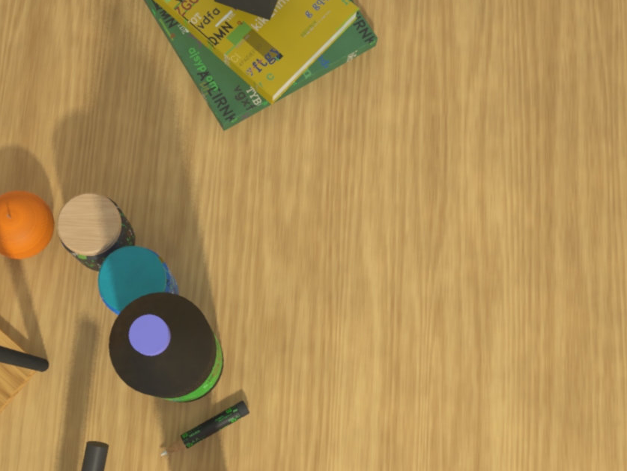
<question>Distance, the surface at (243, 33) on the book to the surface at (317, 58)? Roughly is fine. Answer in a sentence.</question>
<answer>That's roughly 0.09 metres.</answer>
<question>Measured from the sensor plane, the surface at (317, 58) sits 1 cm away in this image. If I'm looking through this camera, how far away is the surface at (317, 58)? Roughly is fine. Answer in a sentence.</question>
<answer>About 1.02 metres, going by the photo. Is 1 cm a typo?</answer>
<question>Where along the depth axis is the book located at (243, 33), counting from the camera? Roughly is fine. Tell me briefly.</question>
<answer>1 metre, roughly.</answer>
